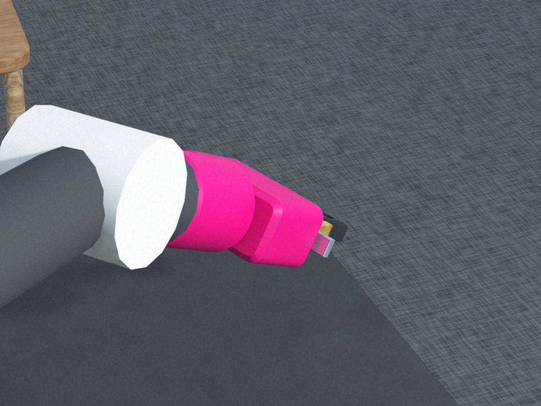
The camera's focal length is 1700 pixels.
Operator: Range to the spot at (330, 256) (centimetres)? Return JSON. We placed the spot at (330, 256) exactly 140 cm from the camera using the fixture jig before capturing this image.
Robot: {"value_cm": 140}
